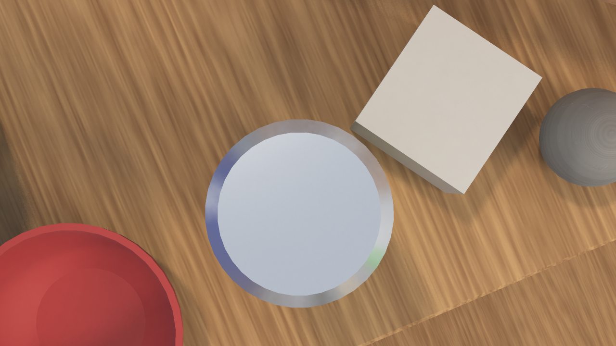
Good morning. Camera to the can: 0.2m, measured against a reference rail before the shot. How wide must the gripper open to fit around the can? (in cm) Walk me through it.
Depth ≈ 20.0 cm (as stated)
Edge pixels: (205, 213), (393, 213)
Size in pixels = 393 - 205 = 188 px
Focal length ≈ 710 px
True size = depth × size in pixels / focal length = 20.0 × 188 / 710 = 5.3 cm
